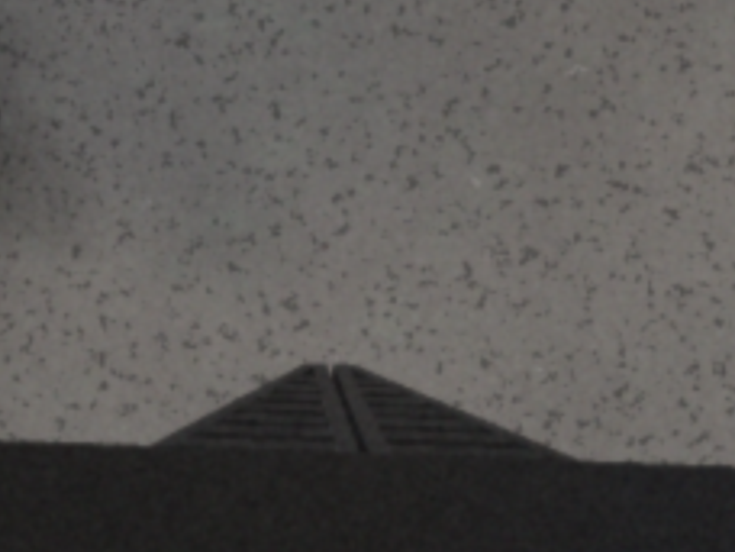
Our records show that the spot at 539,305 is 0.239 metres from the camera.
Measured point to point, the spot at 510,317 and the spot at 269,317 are 0.053 metres apart.
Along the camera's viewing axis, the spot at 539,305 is 0.239 metres out.
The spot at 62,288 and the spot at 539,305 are 0.105 metres apart.
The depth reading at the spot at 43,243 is 0.229 metres.
